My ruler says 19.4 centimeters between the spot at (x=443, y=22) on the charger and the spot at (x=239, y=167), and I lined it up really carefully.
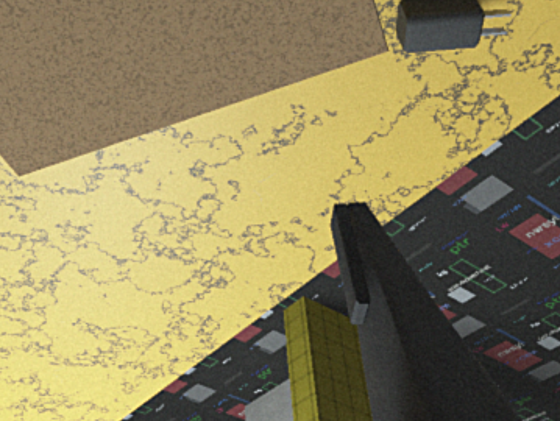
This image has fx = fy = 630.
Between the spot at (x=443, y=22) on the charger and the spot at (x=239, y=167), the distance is 19.4 centimeters.
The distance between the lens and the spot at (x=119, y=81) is 35.3 centimeters.
